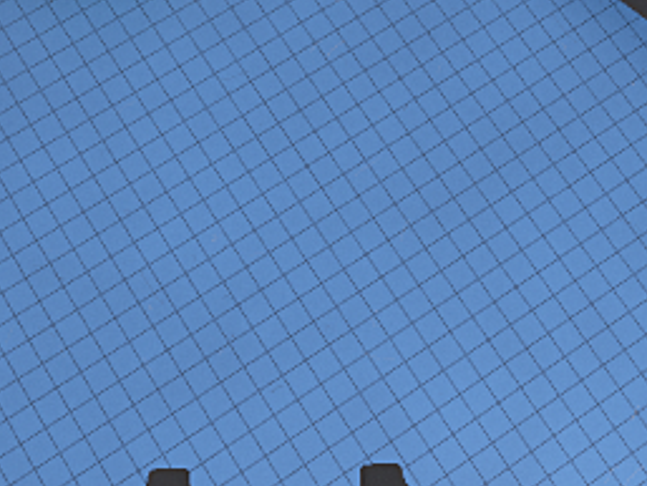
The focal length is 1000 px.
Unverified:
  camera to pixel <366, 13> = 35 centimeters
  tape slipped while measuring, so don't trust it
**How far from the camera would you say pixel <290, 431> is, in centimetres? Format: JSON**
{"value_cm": 37}

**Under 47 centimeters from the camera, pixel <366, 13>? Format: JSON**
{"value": true}

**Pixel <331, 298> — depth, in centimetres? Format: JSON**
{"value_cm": 38}

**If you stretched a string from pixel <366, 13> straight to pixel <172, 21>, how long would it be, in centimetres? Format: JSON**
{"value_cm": 8}

